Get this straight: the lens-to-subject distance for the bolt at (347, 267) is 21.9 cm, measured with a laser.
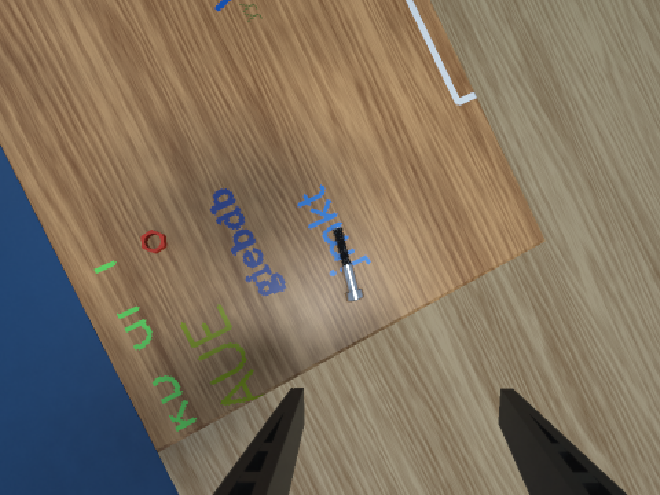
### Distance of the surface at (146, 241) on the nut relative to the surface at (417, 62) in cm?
17.2

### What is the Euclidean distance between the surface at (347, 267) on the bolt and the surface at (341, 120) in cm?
8

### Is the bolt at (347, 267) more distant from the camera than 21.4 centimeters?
Yes.

